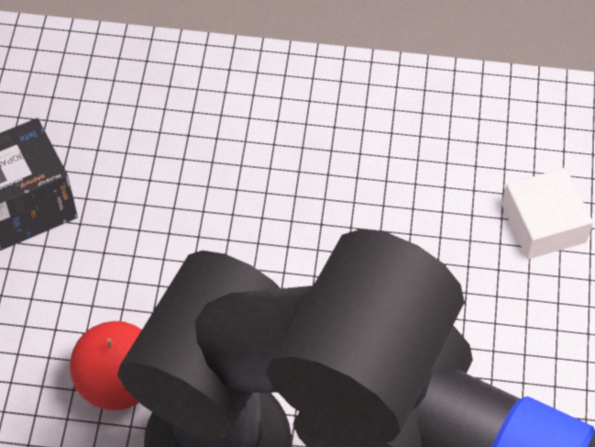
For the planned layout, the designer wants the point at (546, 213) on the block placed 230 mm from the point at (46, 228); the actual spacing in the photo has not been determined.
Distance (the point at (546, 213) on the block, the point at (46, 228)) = 362 mm
